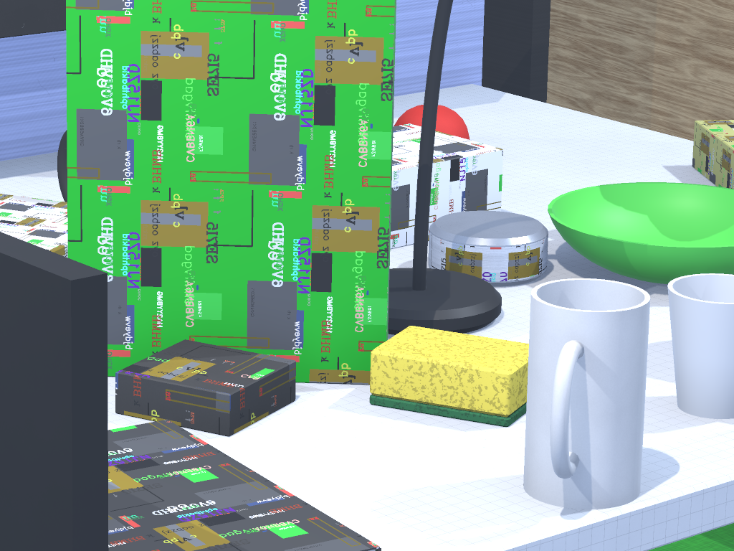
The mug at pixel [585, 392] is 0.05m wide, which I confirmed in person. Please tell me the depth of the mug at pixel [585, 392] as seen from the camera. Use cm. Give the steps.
Physical span = 5.0 cm, as given
Endpoints: (527, 391), (644, 396)
Span in the image = sqrt((644 - 527)**2 + (396 - 391)**2) = 117 px
Focal length ~ 2810 px
Depth = focal length * physical span / span in the image = 2810 * 5.0 / 117 = 120.1 cm
